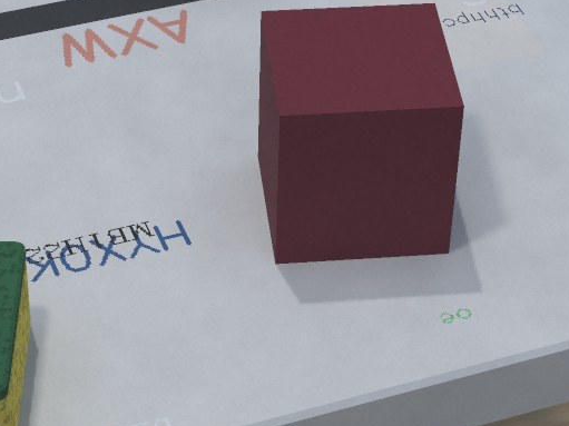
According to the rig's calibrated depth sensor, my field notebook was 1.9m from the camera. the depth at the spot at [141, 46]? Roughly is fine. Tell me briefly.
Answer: Approximately 0.8m.
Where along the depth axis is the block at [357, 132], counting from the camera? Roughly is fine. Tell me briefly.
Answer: Roughly 0.68m from the viewpoint.
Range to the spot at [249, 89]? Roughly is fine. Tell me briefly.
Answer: 0.78m, roughly.
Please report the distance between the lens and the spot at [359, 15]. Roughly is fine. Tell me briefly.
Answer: About 0.71m from the camera.
